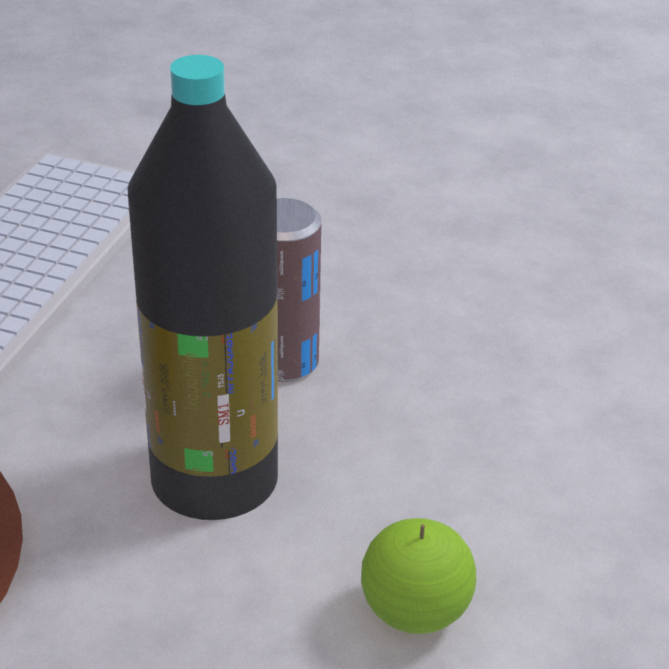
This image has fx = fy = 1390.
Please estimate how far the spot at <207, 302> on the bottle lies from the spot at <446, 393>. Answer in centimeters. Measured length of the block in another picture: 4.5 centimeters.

approximately 27.8 cm

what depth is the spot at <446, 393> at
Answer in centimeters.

approximately 104.3 cm

